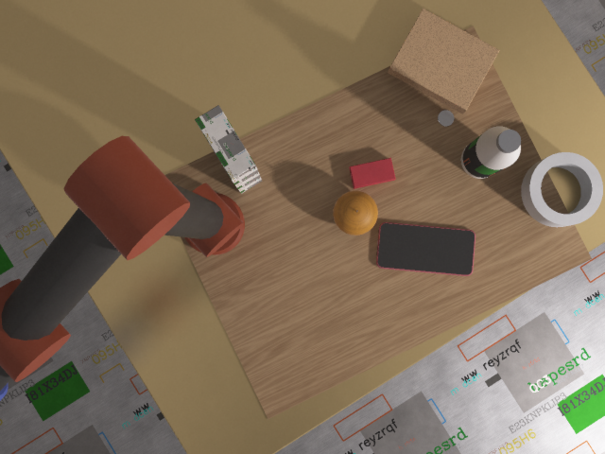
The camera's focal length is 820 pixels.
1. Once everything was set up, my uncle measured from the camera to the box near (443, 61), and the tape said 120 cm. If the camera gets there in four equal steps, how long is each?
30 cm.
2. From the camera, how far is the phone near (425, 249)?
120.5 cm.
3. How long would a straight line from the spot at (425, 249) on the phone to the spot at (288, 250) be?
20.1 cm.
